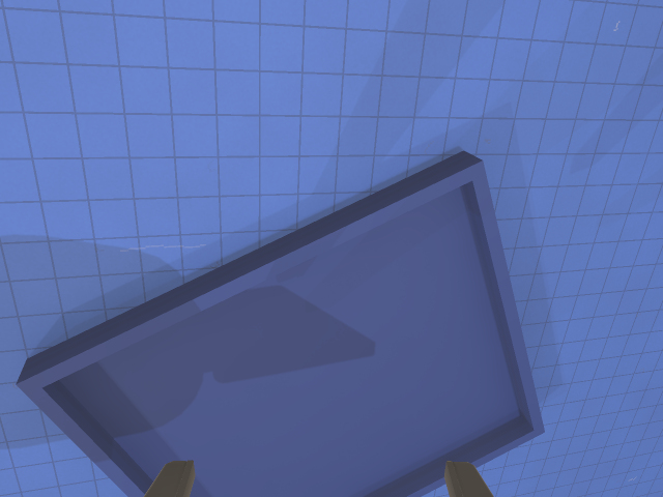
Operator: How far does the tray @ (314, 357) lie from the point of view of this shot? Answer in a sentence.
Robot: Measured from the camera, the tray @ (314, 357) is 0.171 metres away.
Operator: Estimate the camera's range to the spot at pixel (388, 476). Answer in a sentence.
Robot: The spot at pixel (388, 476) sits 0.208 metres from the camera.
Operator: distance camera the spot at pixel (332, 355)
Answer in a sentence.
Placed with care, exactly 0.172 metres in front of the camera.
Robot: The spot at pixel (332, 355) is at a depth of 0.172 metres.
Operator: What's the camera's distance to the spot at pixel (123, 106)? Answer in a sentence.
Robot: The camera is separated from the spot at pixel (123, 106) by 0.125 metres.
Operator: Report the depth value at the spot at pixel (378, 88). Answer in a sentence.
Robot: Relative to the camera, the spot at pixel (378, 88) sits at a depth of 0.14 metres.
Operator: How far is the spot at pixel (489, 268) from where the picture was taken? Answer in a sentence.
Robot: In camera coordinates, the spot at pixel (489, 268) has a depth of 0.168 metres.
